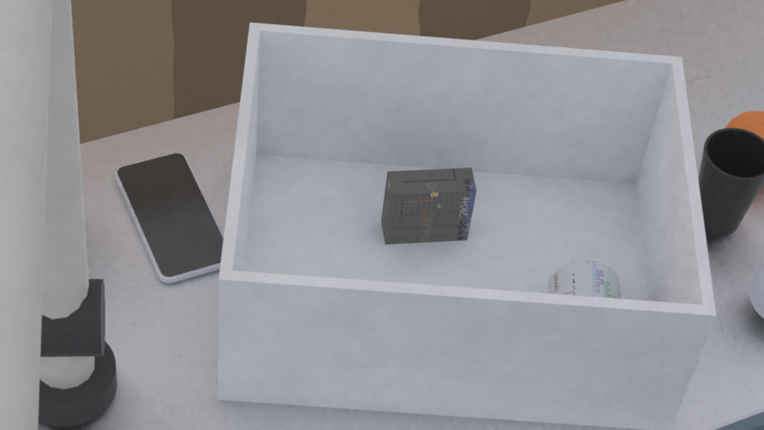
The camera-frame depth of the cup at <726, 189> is 1.52 m.
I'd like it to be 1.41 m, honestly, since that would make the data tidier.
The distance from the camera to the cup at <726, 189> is 1.52 m.
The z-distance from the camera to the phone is 1.53 m.
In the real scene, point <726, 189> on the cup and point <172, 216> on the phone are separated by 0.52 m, point to point.
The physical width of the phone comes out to 0.07 m.
